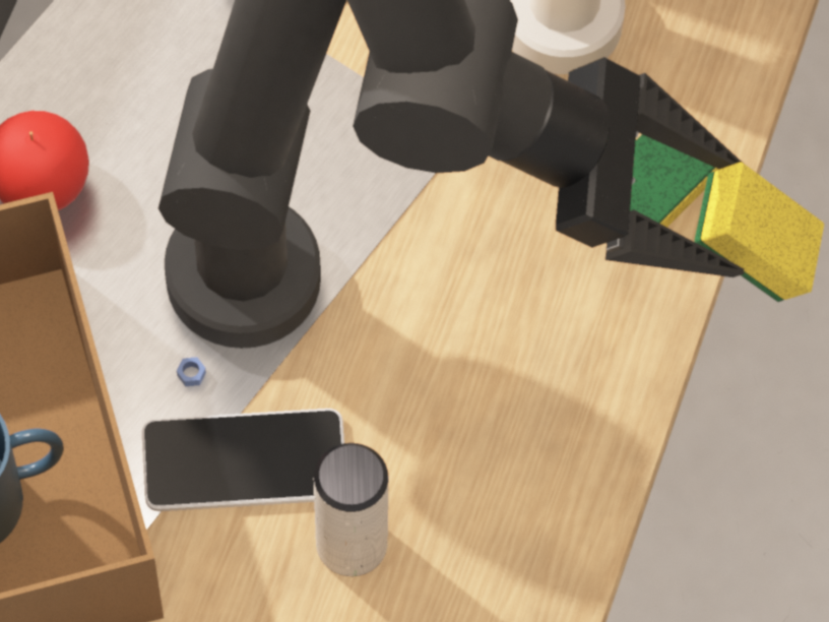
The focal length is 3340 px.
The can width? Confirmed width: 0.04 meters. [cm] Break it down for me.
True size = 4.0 cm (from the question)
There's nothing to calculate: the width is 4.0 cm.
